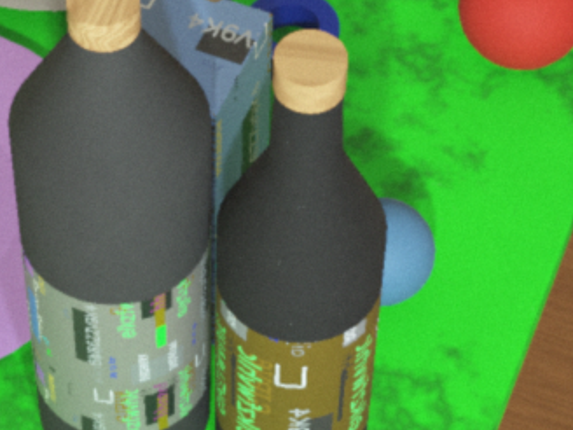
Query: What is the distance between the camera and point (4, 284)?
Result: 48.6 inches, roughly.
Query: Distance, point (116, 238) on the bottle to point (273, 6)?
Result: The distance is about 14.2 inches.
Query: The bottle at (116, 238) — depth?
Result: The depth is 39.8 inches.
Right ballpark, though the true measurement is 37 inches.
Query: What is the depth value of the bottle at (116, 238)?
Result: It's 37 inches away.
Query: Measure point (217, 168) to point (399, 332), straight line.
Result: 6.5 inches
